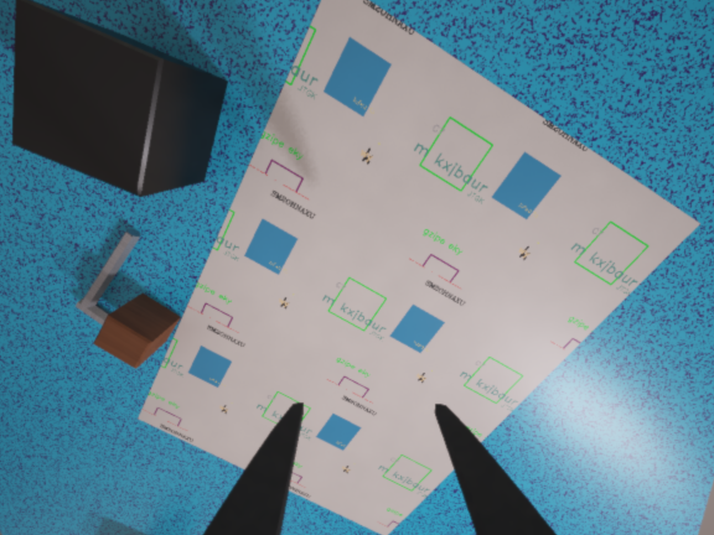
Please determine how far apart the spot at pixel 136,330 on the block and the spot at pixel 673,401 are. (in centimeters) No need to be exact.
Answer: 32 cm
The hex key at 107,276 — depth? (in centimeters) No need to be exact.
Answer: 20 cm
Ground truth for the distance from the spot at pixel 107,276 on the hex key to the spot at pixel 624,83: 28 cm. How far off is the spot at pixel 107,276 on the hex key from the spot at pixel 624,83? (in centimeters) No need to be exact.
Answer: 28 cm
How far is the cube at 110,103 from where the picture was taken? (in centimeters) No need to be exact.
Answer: 12 cm
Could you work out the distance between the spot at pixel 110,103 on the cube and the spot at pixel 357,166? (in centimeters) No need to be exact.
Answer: 10 cm
